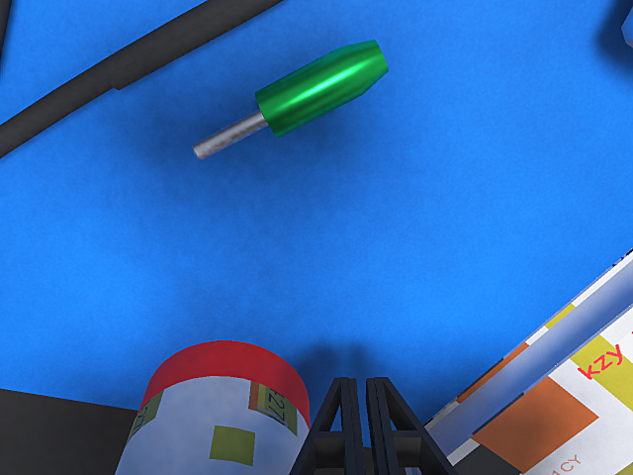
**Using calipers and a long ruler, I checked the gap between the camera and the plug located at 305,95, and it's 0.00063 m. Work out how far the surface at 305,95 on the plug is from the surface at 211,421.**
about 0.073 m

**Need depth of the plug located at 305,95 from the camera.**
Roughly 0.108 m. The 0.00063 m figure must have the wrong number or unit.

